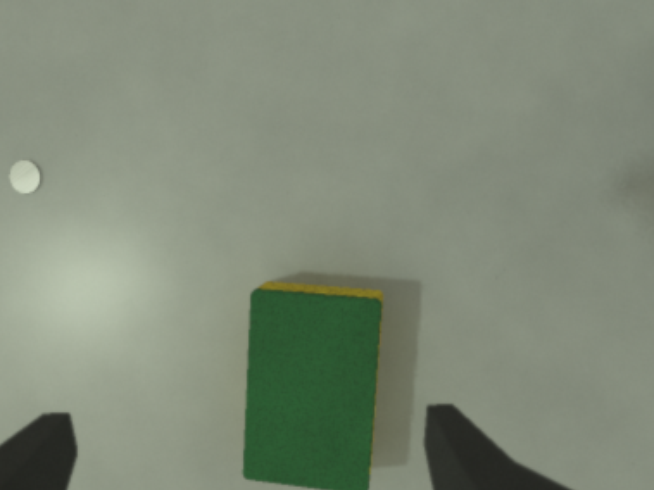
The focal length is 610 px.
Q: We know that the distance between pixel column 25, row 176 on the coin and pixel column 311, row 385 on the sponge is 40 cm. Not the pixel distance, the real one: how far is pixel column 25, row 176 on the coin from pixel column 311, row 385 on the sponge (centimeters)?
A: 40 cm
